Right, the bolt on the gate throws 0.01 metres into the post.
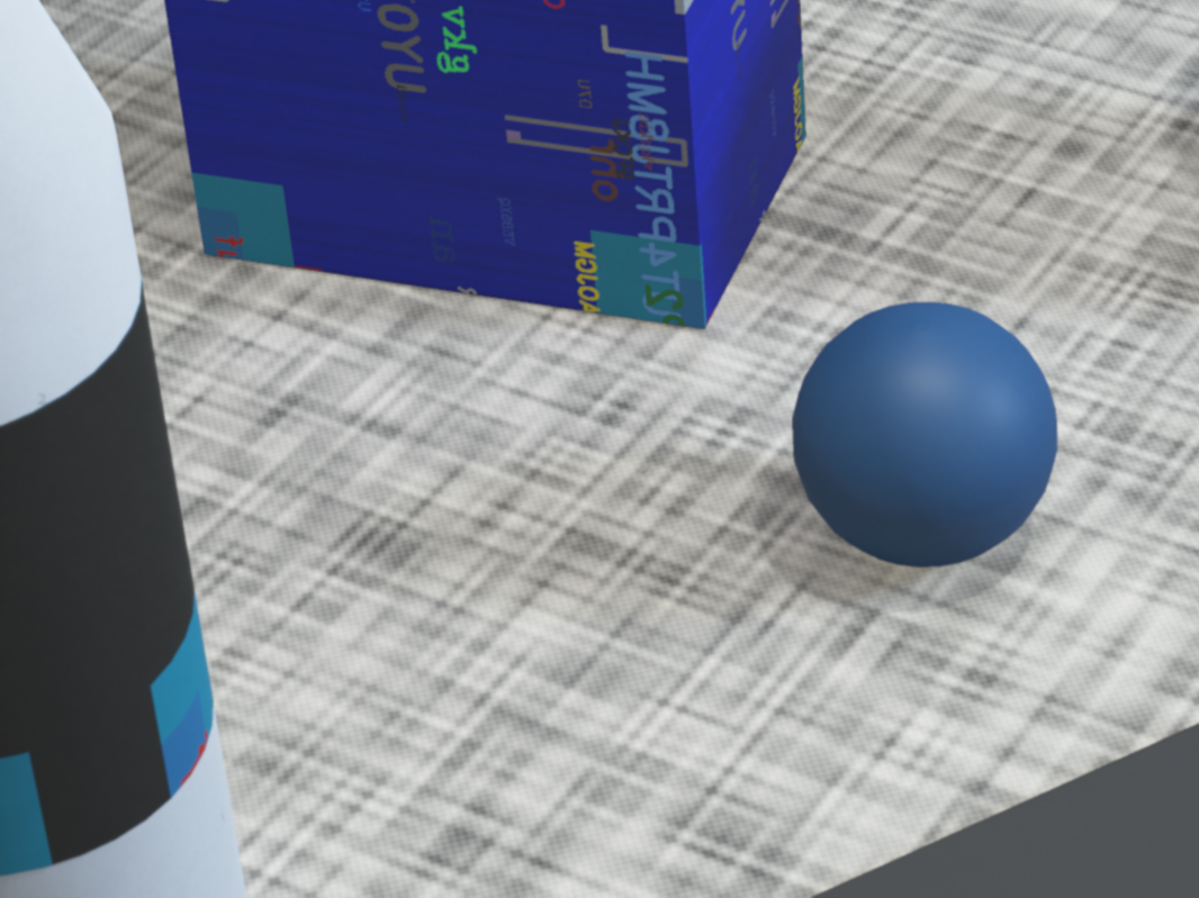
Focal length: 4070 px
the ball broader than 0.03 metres yes
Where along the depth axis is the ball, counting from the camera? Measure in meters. 0.63 metres
